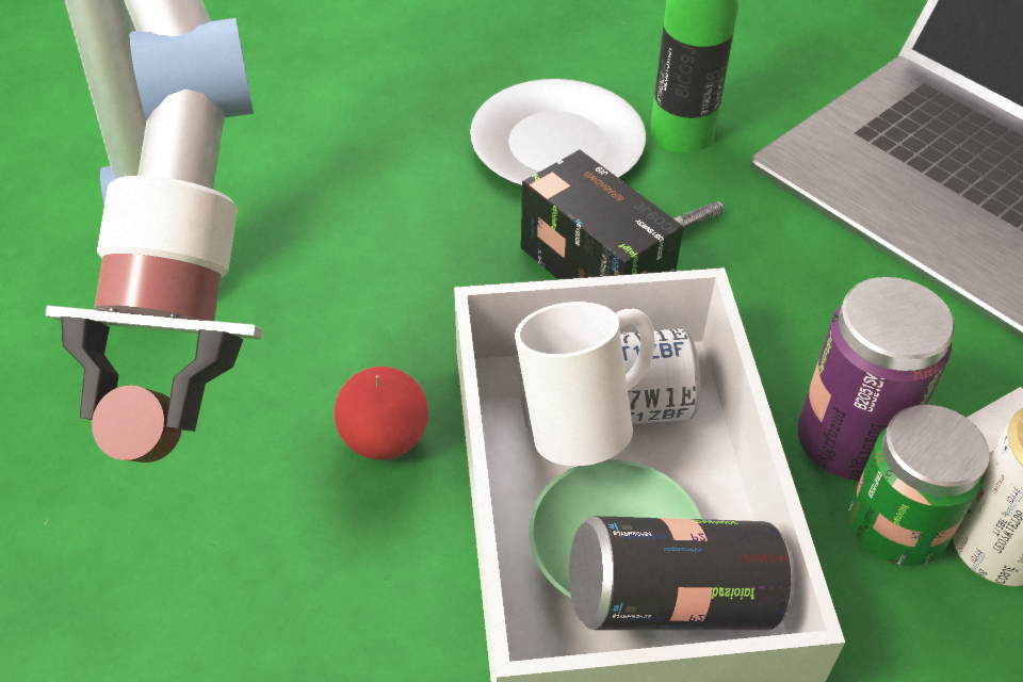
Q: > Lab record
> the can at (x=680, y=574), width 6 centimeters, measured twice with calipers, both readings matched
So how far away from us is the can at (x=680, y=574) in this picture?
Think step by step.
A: True span = 6.0 cm (as stated)
Opposite edges: (681, 630), (682, 519)
Span in the image = sqrt((682 - 681)^2 + (630 - 519)^2) = 111 px
Focal length: about 1150 px
Distance from the camera = focal length * true span / span in the image = 1150 * 6.0 / 111 = 62.2 cm
